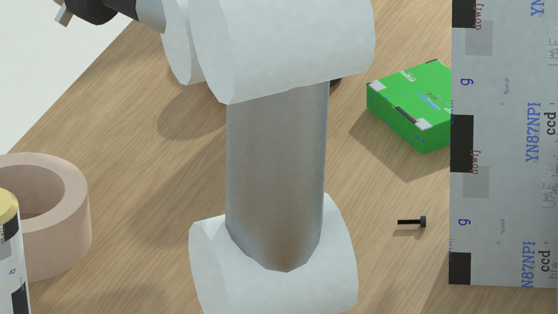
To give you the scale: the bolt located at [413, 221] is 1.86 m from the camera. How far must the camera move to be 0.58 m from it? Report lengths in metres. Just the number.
1.28
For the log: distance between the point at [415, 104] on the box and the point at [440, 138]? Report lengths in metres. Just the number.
0.04
